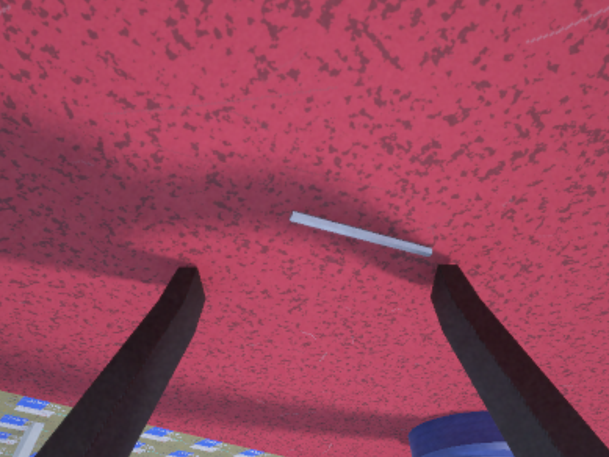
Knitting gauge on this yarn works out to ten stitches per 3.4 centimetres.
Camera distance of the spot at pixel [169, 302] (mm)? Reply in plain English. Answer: Measured from the camera, the spot at pixel [169, 302] is 118 mm away.
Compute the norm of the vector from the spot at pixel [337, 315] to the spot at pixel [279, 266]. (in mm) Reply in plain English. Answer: Measured point to point, the spot at pixel [337, 315] and the spot at pixel [279, 266] are 41 mm apart.
